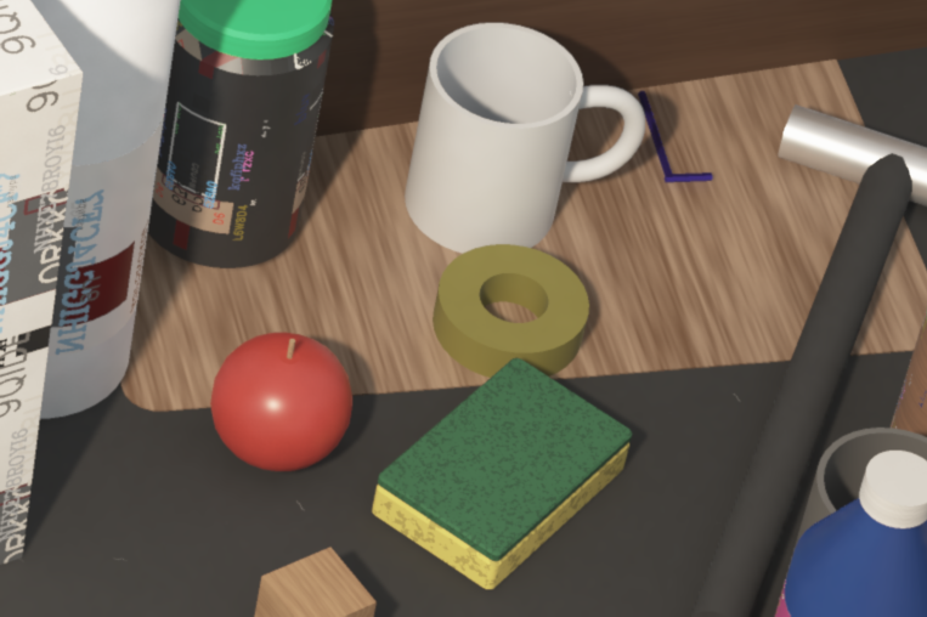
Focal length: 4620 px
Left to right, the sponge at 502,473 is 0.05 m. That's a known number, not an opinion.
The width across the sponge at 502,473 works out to 0.05 m.
